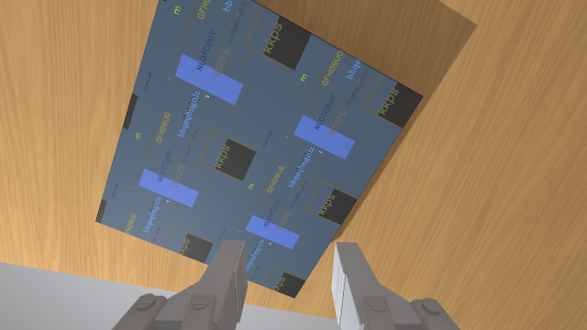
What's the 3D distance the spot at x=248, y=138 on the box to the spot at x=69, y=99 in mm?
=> 151
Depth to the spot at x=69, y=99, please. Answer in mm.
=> 191
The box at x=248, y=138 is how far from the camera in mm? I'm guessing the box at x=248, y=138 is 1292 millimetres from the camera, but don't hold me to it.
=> 162
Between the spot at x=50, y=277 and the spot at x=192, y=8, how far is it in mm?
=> 1635
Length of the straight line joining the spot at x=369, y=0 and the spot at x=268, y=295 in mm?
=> 273
